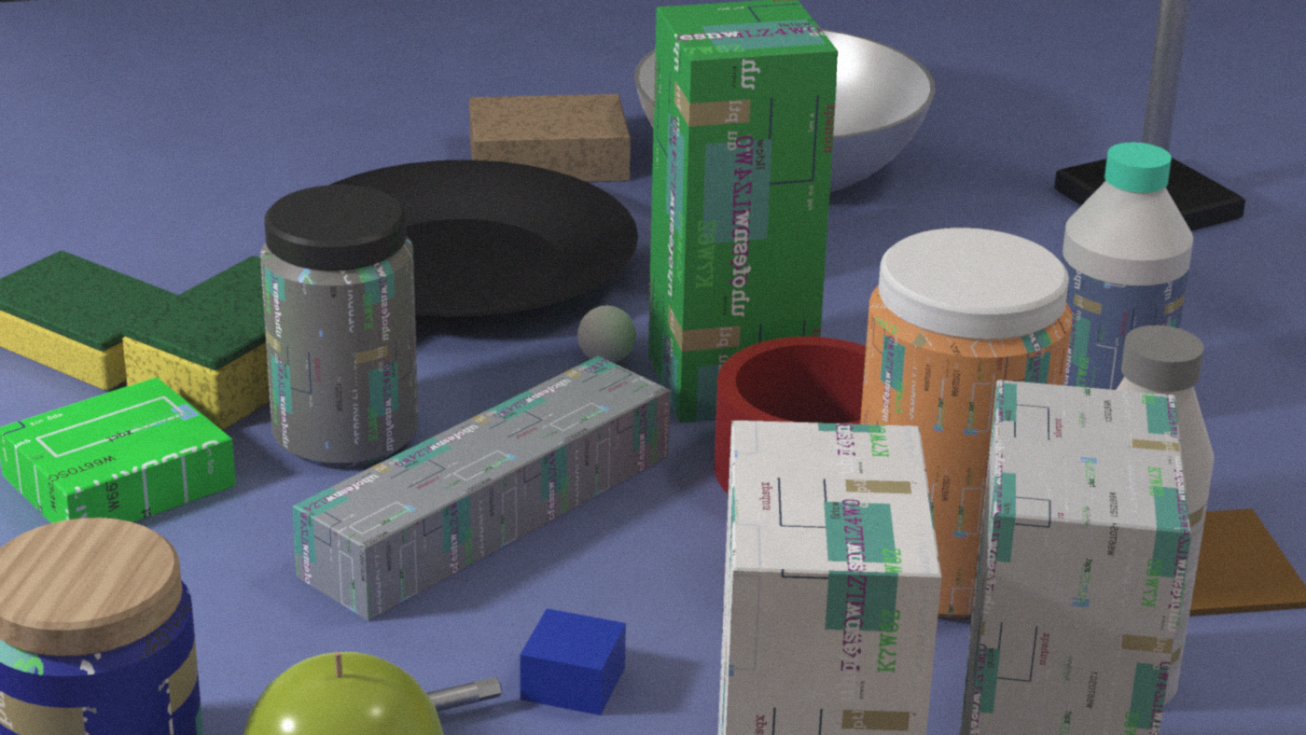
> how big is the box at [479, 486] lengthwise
close to 19.9cm
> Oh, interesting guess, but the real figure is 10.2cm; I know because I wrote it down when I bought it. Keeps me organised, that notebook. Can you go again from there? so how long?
10.2cm.
